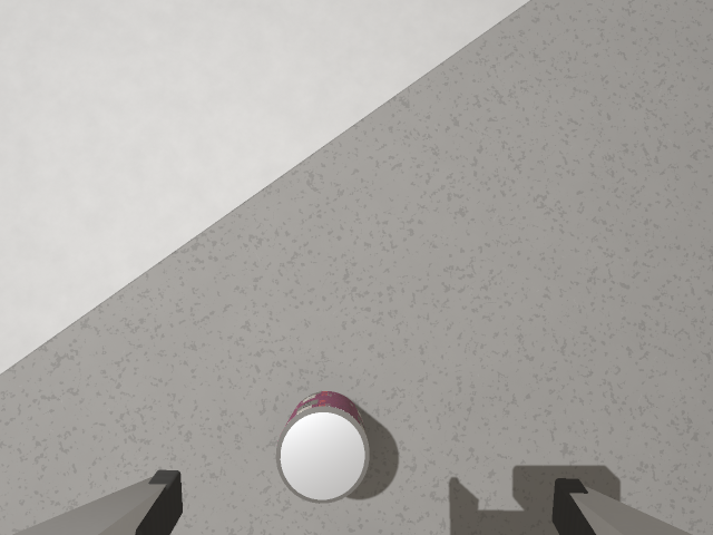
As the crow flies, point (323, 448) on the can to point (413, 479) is 15.1 cm.
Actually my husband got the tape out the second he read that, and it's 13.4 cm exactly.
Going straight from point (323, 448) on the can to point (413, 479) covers 13.4 cm.
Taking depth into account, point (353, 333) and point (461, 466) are 15.2 cm apart.
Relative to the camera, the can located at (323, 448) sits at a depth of 34.8 cm.
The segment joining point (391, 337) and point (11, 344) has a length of 100.4 cm.
